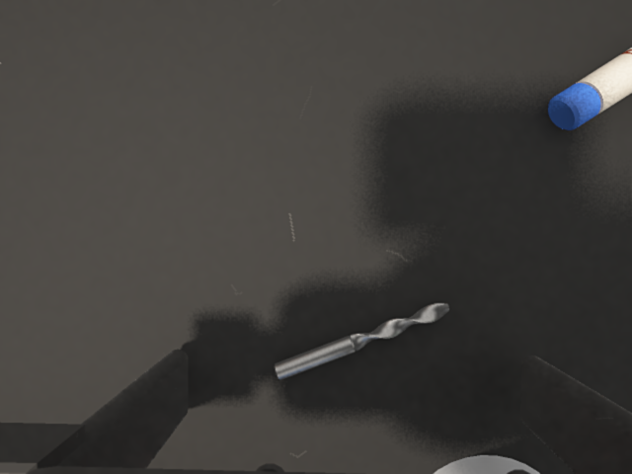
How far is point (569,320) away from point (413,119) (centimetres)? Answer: 8.6 cm
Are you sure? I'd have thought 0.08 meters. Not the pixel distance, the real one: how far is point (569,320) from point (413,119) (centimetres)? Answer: 8.6 cm
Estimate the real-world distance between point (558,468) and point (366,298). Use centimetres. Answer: 8.7 cm
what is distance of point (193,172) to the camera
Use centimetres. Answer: 13 cm
